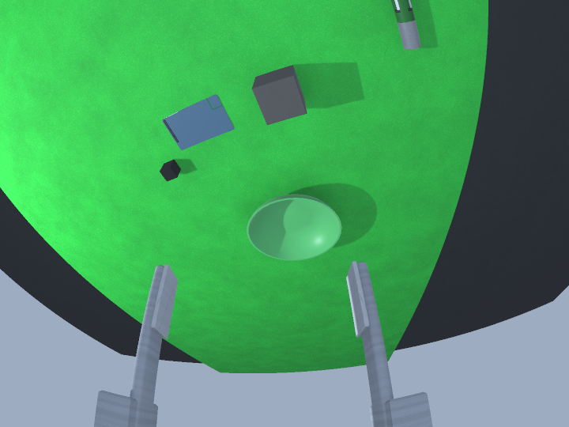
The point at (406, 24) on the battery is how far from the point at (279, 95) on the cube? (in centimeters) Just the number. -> 16.2
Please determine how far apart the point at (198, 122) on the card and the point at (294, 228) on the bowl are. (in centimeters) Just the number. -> 23.8
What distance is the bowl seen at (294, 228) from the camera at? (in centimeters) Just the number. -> 47.3
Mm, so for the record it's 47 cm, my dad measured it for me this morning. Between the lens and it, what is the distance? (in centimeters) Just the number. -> 47
